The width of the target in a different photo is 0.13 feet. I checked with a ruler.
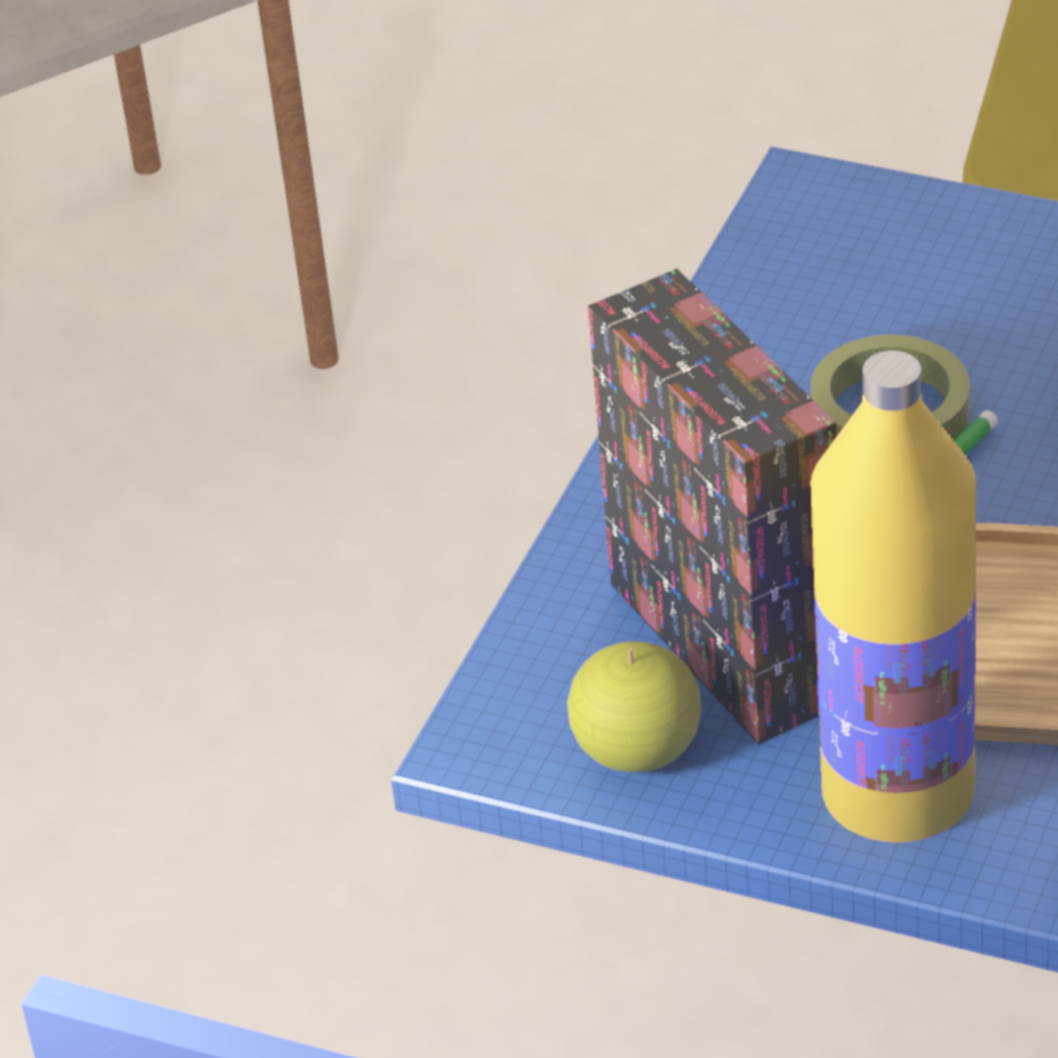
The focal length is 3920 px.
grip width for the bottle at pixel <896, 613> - 0.3 feet.
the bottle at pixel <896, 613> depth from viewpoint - 6.9 feet.
